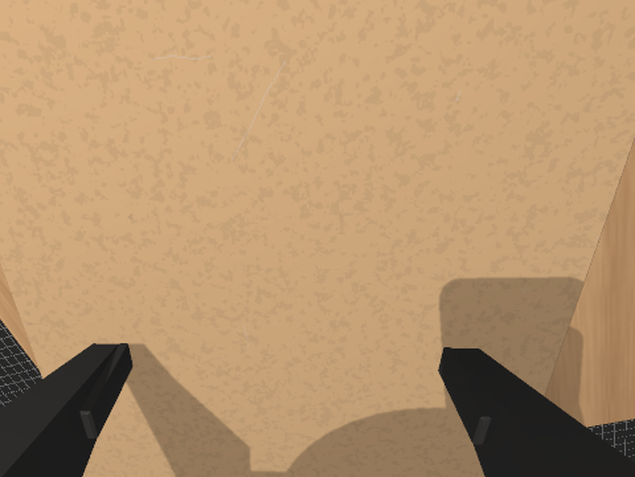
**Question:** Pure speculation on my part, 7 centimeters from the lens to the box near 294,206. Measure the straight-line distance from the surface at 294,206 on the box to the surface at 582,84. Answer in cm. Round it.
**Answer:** around 6 centimeters

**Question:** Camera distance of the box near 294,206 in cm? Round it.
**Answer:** around 8 centimeters

